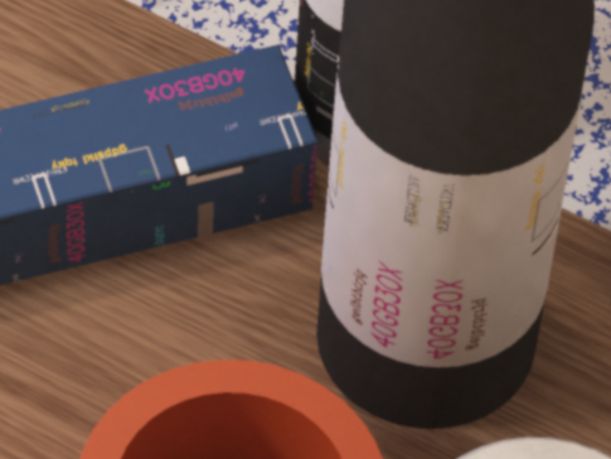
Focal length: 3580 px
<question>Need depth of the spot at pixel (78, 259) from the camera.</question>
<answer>About 49.1 in.</answer>
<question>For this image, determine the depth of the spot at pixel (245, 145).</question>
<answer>About 48.5 in.</answer>
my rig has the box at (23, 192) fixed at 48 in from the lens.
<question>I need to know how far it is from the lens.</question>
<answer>48 in.</answer>
